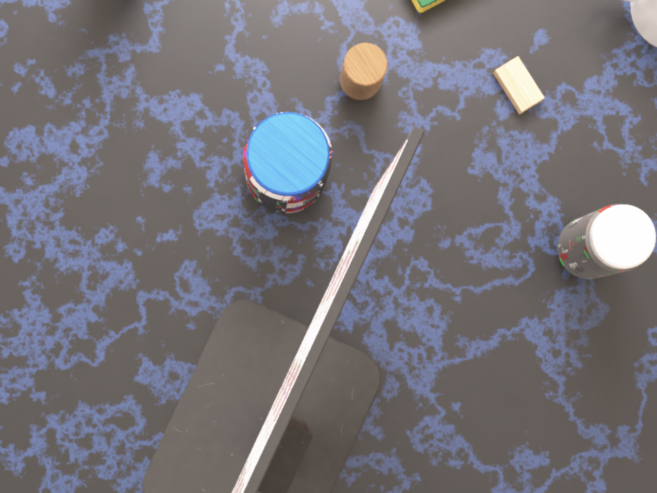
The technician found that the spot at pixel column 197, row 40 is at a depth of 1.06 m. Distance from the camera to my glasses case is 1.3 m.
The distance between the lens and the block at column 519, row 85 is 1.06 m.
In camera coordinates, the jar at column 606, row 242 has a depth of 0.95 m.
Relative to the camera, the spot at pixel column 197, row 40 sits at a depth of 1.06 m.
